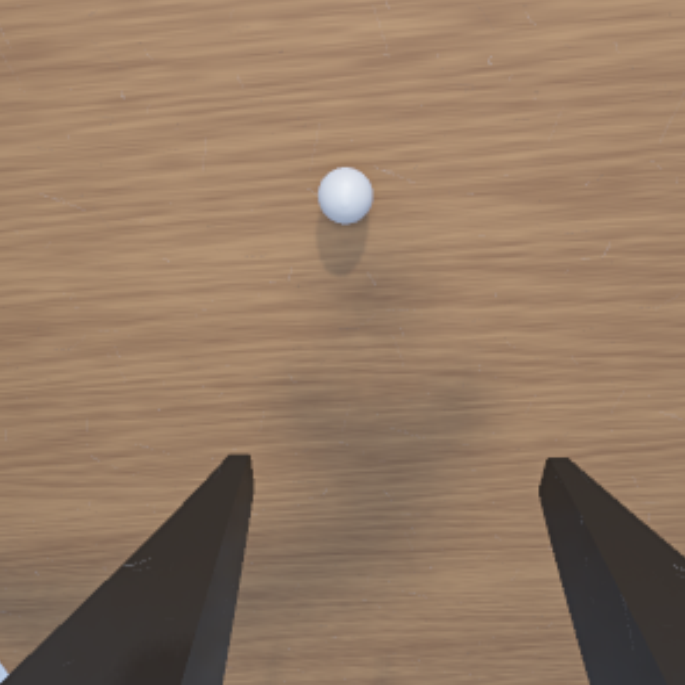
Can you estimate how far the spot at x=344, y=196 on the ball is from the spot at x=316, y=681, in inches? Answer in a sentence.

Measured in 3D, the distance from the spot at x=344, y=196 on the ball to the spot at x=316, y=681 is 18.3 inches.

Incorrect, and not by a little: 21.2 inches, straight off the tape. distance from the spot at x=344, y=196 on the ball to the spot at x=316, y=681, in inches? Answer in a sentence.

A straight line from the spot at x=344, y=196 on the ball to the spot at x=316, y=681 would be 21.2 inches long.

